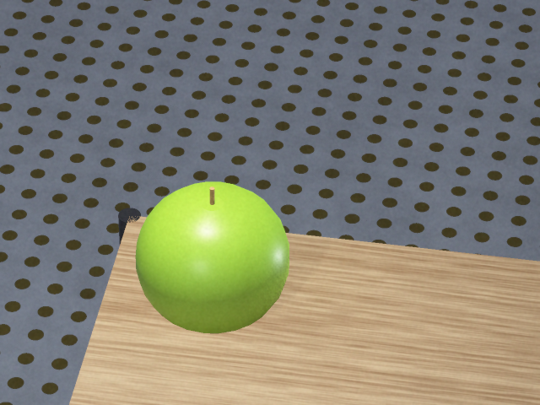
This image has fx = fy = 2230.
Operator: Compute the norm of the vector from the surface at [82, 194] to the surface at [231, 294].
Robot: ~214.2 centimeters
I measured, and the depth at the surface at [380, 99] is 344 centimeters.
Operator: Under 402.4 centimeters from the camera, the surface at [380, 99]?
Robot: Yep.
